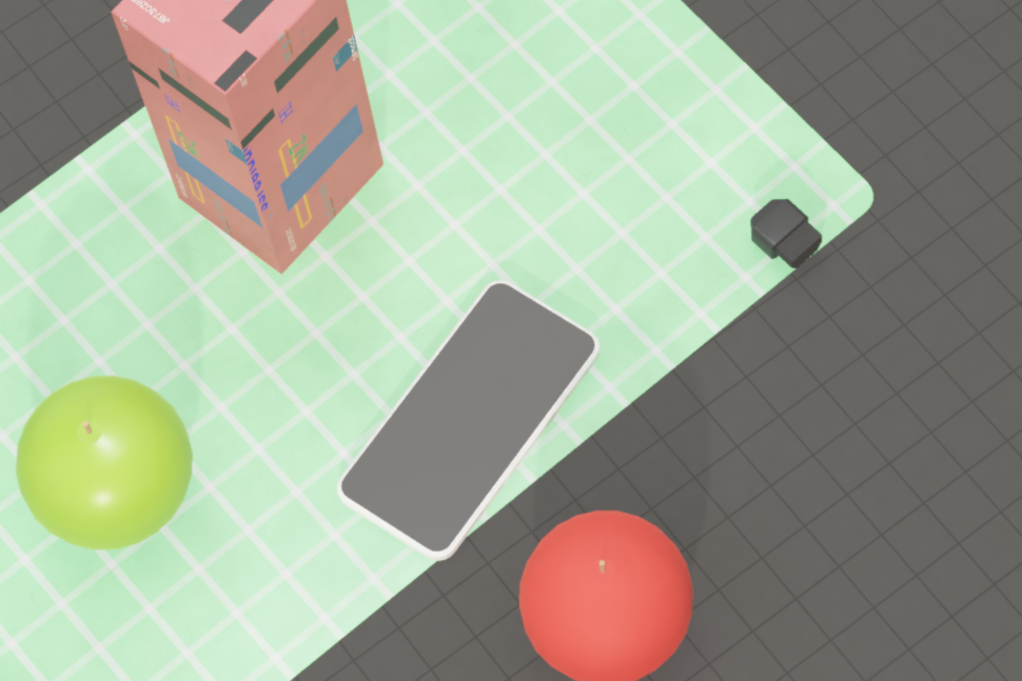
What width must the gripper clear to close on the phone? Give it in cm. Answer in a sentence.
I'd put it at 7cm.
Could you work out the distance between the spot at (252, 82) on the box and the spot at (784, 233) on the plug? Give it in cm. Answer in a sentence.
It comes to 30cm.
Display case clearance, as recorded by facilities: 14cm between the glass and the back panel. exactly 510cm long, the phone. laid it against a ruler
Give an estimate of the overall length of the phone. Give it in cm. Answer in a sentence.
It looks closer to 14cm, so I'd double-check that 510cm.
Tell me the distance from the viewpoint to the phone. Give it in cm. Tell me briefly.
Roughly 158cm.
